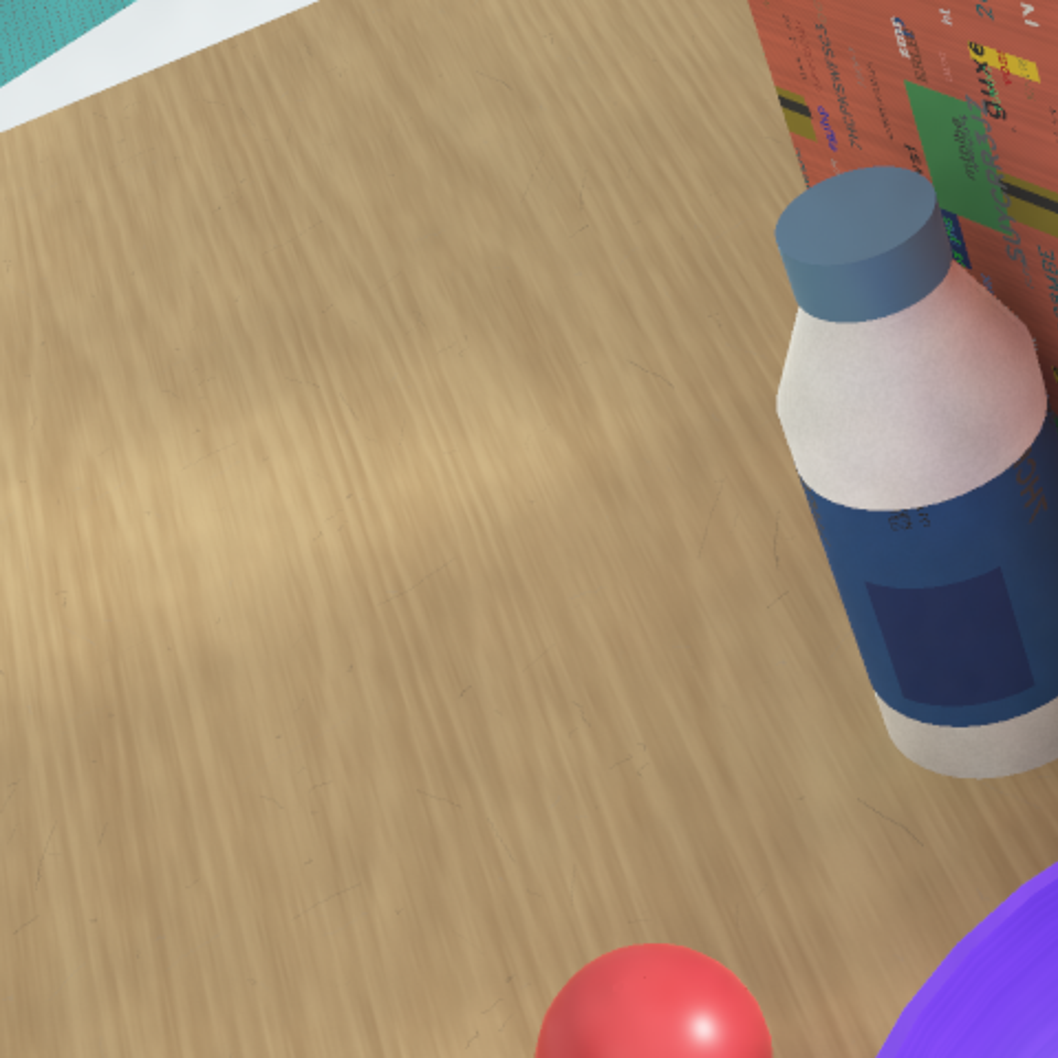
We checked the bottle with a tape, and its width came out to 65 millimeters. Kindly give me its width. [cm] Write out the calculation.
True span ≈ 6.5 cm (as stated)
Answer: 6.5 cm
